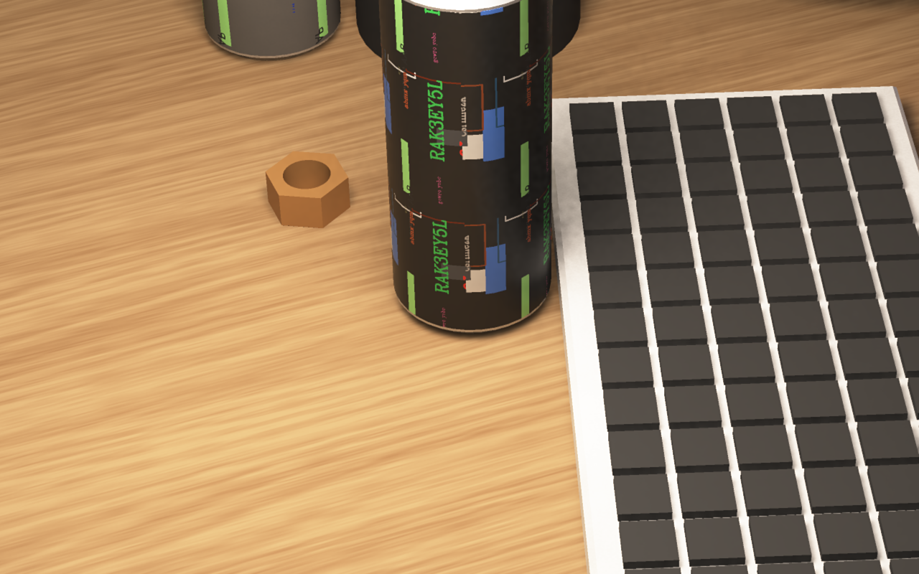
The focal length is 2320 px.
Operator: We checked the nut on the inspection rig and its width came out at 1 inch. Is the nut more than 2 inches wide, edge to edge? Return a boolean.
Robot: False
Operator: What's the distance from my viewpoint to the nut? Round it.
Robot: That's 28 inches.
